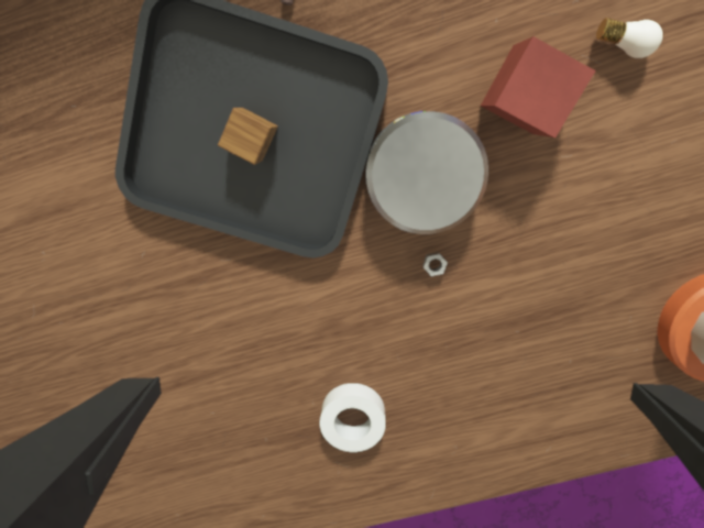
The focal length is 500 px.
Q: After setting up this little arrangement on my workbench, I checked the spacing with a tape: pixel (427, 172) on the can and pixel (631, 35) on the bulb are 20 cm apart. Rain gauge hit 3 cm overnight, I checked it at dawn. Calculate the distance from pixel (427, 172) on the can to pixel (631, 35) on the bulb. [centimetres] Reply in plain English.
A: It comes to 20 cm.
